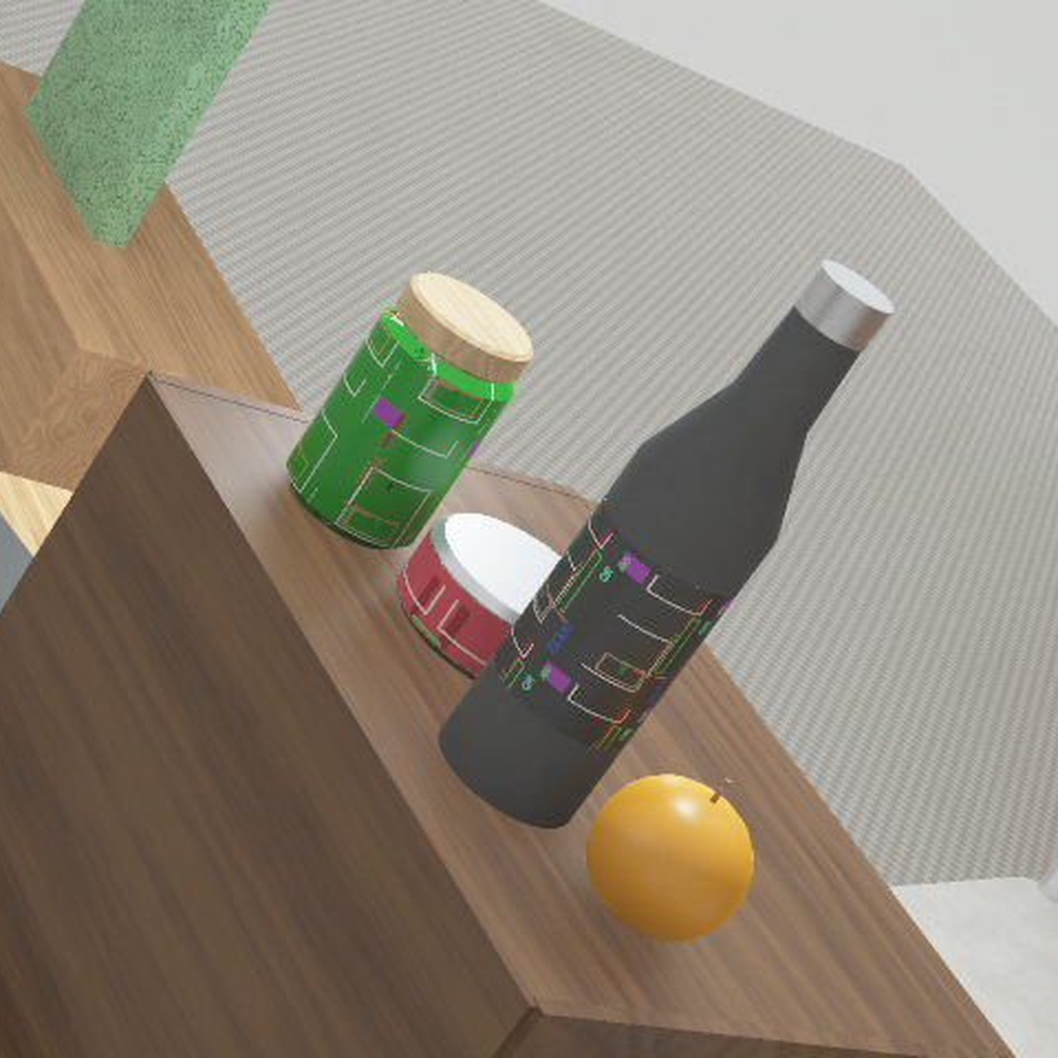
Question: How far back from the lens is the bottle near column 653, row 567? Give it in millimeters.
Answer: Close to 1013 mm.

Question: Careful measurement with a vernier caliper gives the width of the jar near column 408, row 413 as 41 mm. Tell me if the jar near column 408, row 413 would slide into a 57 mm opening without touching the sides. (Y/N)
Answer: Y.

